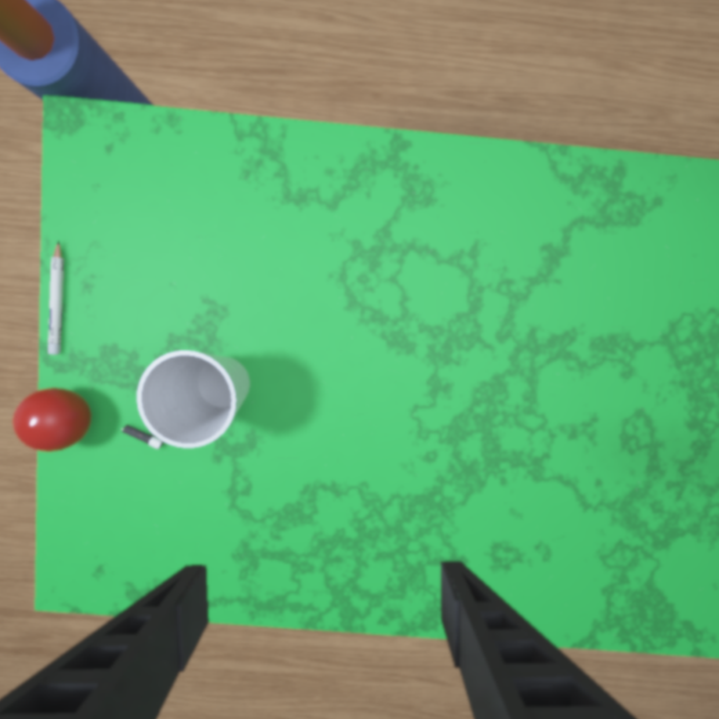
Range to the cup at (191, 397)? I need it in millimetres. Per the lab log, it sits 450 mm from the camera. 450 mm
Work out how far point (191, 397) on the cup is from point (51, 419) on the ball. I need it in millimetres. 129 mm
